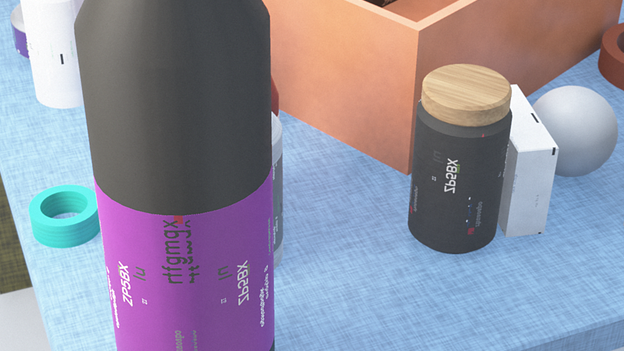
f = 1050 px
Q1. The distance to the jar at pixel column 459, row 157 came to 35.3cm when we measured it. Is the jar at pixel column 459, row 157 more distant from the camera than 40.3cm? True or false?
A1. False.

